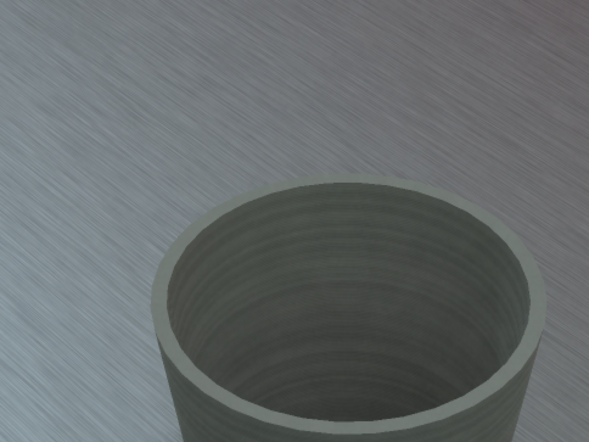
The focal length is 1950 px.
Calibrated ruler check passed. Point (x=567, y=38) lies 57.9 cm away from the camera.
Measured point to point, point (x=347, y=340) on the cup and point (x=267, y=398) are 2.1 cm apart.
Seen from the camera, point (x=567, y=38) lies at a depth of 57.9 cm.
